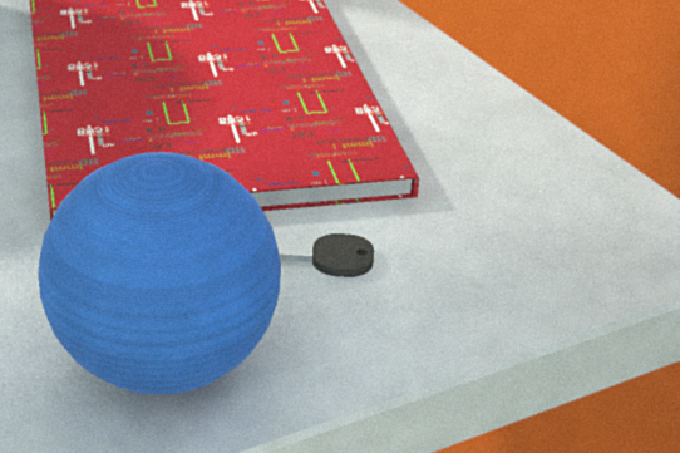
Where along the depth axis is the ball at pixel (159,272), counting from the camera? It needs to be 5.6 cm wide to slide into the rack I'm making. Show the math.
Physical size ≈ 7.0 cm
Endpoints: (74, 188), (244, 358)
Size in pixels = sqrt((244 - 74)^2 + (358 - 188)^2) = 240 px
Focal length ≈ 1300 px
Distance = focal length * physical size / size in pixels = 1300 * 7.0 / 240 = 37.9 cm
